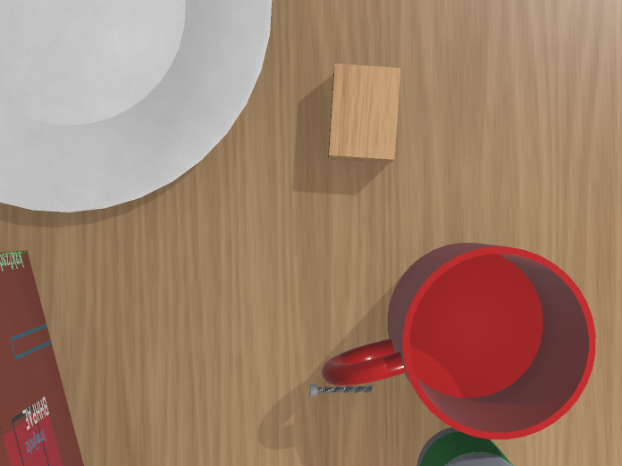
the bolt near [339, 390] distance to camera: 620 mm
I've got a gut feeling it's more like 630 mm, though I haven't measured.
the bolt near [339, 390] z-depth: 620 mm
